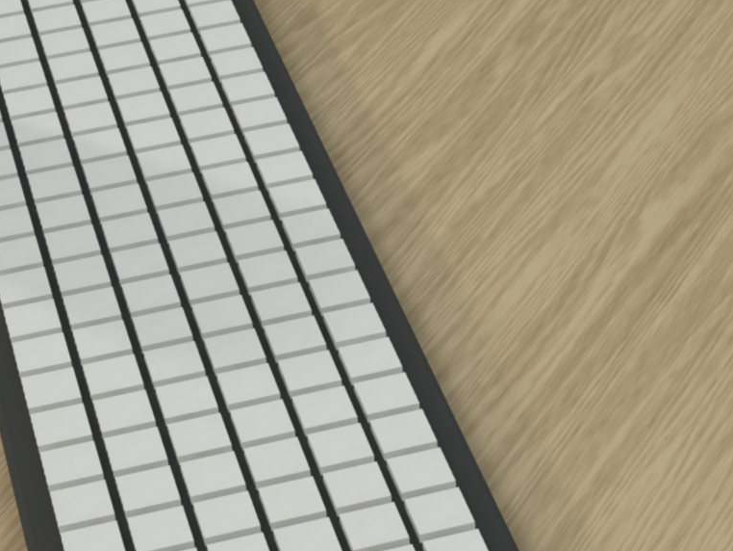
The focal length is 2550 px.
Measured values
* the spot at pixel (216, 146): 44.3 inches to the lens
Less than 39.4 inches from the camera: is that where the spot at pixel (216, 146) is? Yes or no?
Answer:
no
